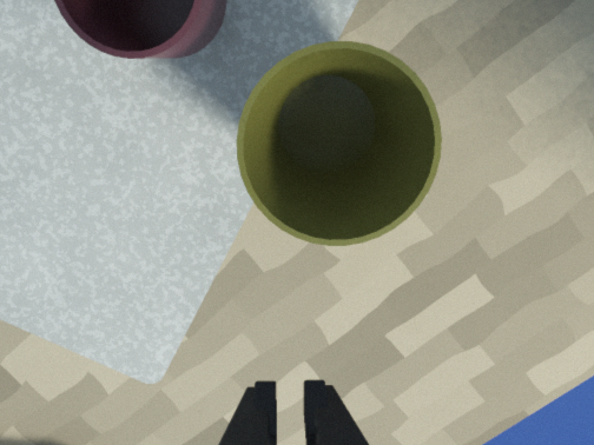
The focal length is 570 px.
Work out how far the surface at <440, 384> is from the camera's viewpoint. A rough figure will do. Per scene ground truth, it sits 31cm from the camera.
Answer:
31cm
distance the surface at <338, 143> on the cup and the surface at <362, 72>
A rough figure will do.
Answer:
5cm
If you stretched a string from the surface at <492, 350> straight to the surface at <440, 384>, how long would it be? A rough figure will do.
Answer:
3cm
